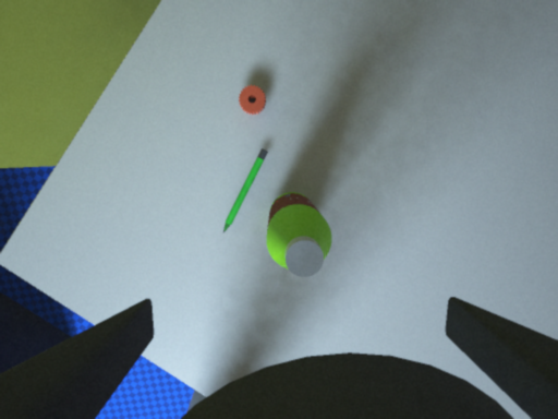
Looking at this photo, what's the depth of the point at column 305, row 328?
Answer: 17.4 inches
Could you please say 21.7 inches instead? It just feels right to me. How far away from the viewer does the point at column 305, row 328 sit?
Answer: 17.4 inches
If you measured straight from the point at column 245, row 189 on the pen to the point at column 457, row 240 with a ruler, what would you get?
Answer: 12.1 inches
